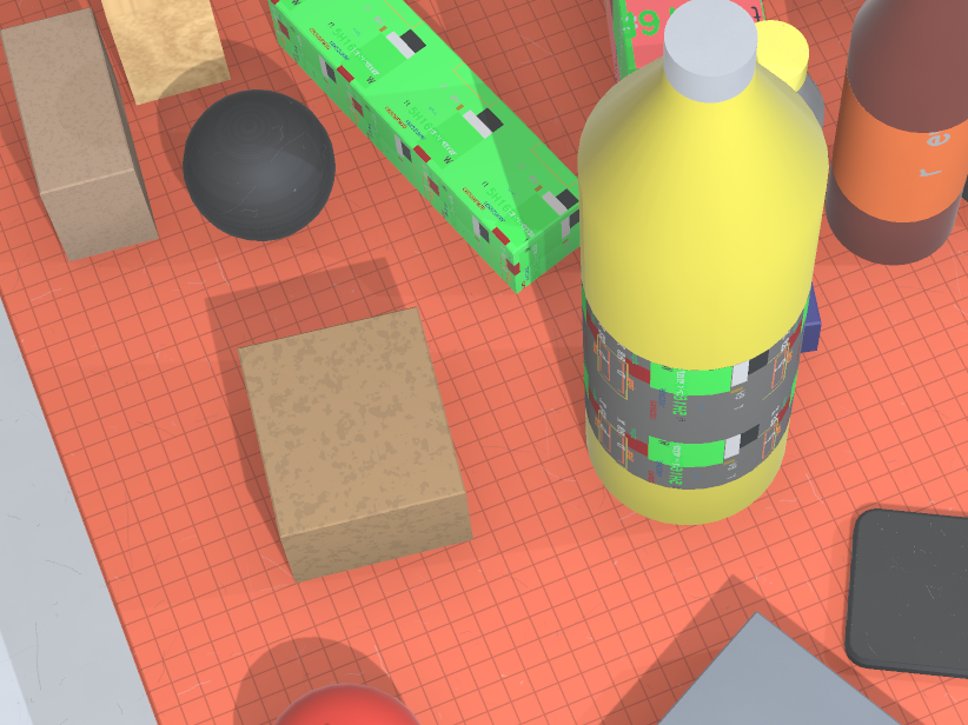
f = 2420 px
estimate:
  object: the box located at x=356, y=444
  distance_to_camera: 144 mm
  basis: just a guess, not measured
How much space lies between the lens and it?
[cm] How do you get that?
Actual size ≈ 7.6 cm
Opposite edges: (264, 466), (446, 423)
Apparent size = √((446 - 264)² + (466 - 423)²) = 187 px
Depth = focal length · actual size / apparent size = 2420 · 7.6 / 187 = 98.4 cm
